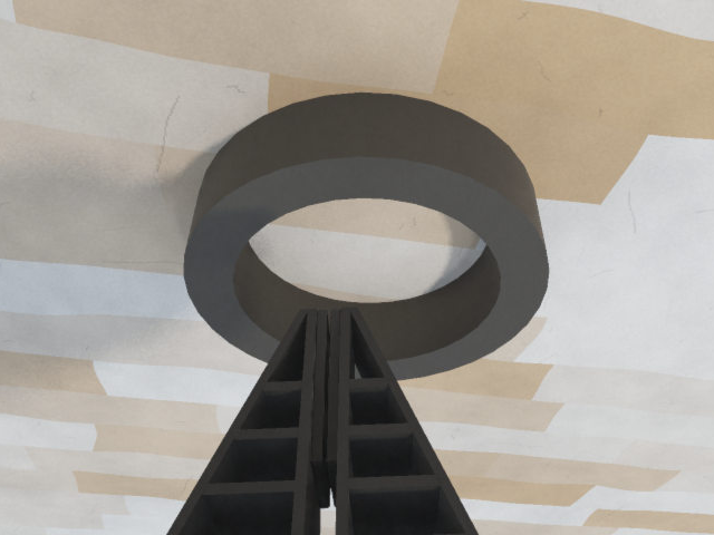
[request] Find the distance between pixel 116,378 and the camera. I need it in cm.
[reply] Close to 28.8 cm.
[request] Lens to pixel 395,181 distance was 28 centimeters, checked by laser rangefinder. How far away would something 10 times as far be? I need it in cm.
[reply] Going by the figure you gave, it's 280 cm.
